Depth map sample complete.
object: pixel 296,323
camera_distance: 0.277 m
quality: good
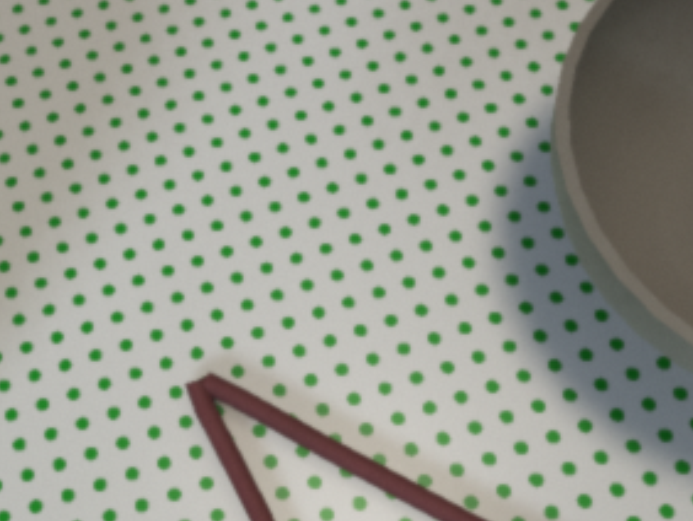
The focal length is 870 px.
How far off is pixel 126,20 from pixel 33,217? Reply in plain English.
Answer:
It comes to 0.085 m.
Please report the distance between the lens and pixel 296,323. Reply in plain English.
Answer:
0.277 m, going by the figure you gave.
